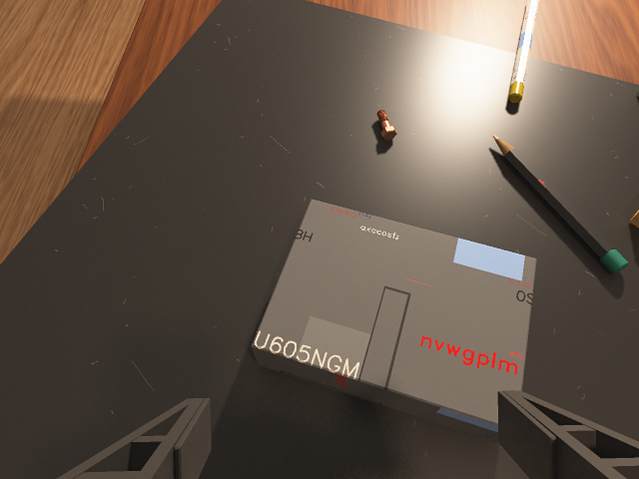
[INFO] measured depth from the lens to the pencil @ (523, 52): 37 centimetres
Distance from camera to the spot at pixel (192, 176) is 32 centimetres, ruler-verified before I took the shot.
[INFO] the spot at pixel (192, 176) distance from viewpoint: 32 centimetres
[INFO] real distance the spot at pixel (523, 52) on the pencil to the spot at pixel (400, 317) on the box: 25 centimetres
